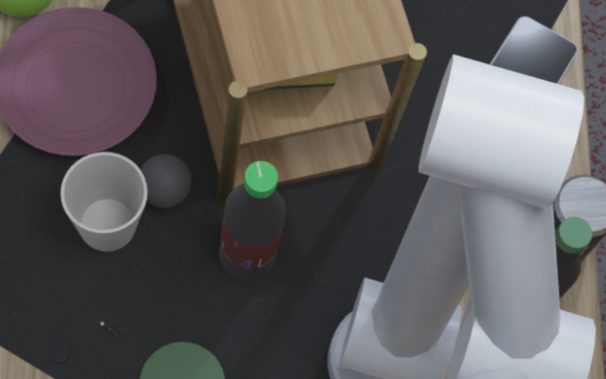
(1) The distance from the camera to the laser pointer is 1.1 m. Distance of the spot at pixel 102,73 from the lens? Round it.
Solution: 1.6 m.
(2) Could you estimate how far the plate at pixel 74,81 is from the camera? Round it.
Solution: 1.6 m.
